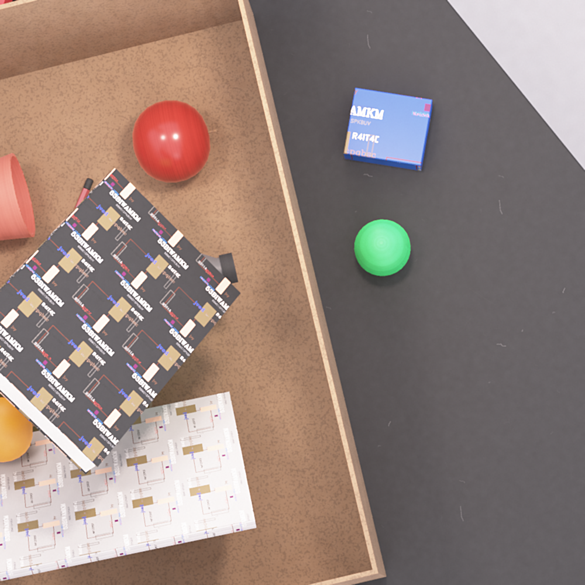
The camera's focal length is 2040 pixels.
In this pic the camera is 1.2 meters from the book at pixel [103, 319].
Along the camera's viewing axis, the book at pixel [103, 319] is 1.2 meters out.
